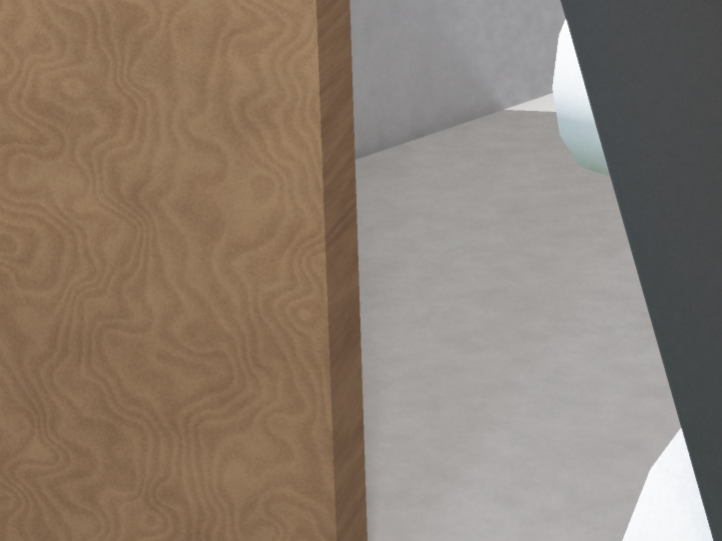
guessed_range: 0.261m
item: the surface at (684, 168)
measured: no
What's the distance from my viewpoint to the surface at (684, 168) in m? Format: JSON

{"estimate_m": 0.359}

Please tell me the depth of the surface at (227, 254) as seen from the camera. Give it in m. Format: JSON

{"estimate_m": 2.233}

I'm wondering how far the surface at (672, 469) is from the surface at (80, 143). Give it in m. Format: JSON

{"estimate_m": 1.817}

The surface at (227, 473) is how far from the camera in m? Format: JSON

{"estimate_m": 2.32}

